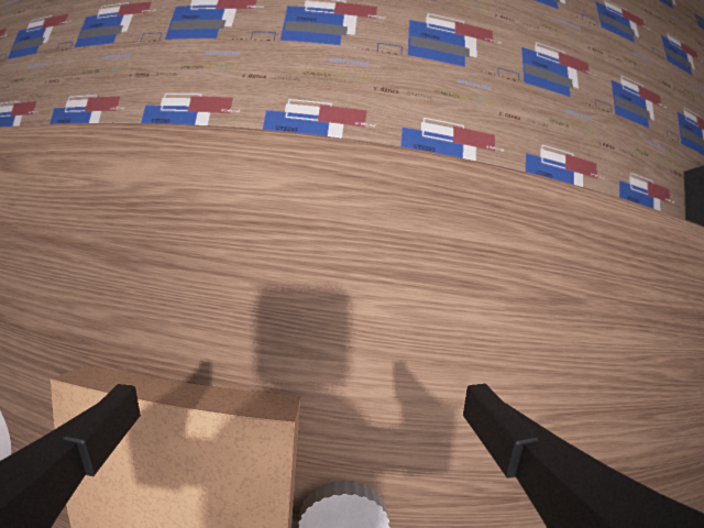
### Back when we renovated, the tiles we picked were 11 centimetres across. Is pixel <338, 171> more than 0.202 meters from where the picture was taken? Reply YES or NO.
YES

